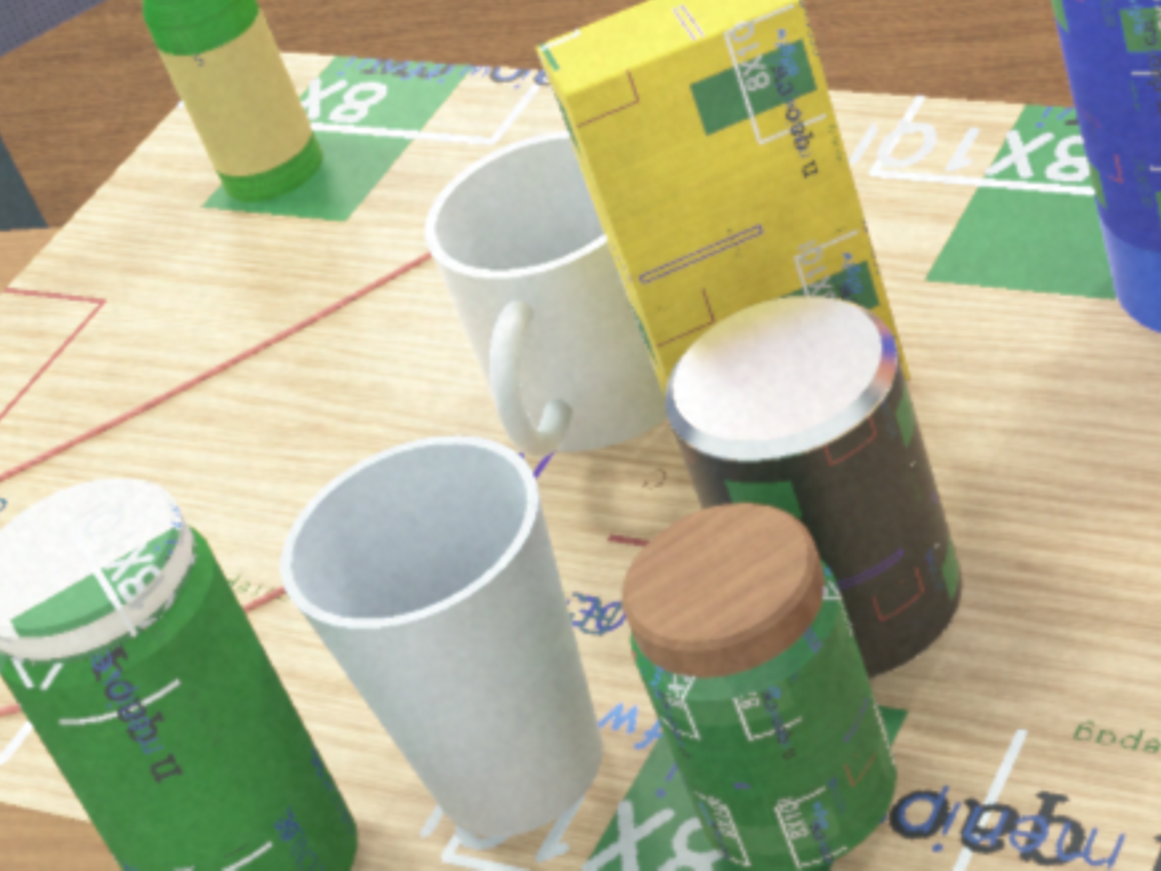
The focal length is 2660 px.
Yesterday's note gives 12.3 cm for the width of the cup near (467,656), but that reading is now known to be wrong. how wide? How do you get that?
Depth ≈ 79.8 cm
Edges: (369, 703), (557, 569)
Apparent span = √((557 − 369)² + (703 − 569)²) = 231 px
Actual span = depth × apparent span ÷ focal length = 79.8 × 231 ÷ 2660 = 6.9 cm
